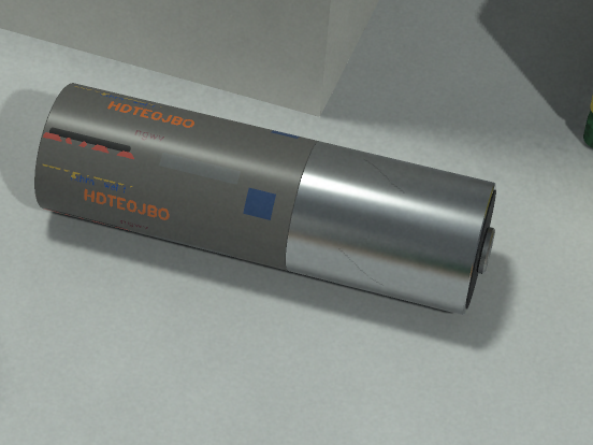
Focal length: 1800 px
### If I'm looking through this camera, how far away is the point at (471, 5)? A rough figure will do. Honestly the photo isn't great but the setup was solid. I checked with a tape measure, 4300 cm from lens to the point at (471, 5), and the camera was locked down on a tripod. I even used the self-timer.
About 34 cm, going by the photo. Is 4300 cm a typo?

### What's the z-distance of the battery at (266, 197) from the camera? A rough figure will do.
27 cm, roughly.

